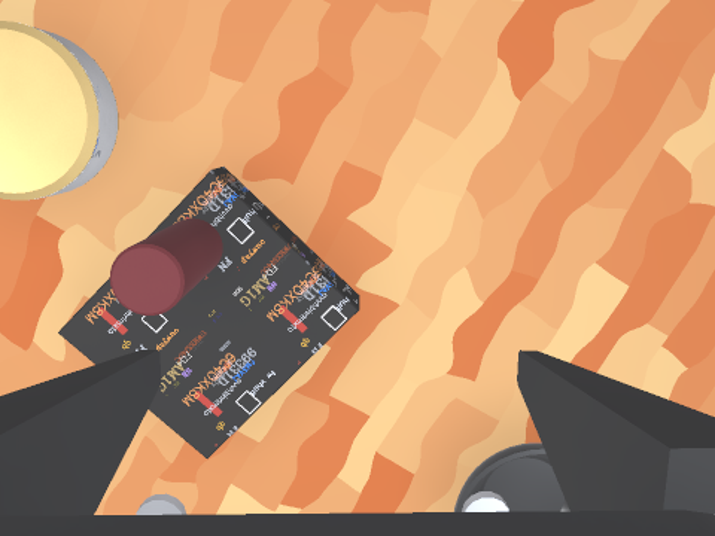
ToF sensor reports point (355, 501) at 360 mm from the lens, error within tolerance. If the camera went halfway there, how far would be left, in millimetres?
180 mm
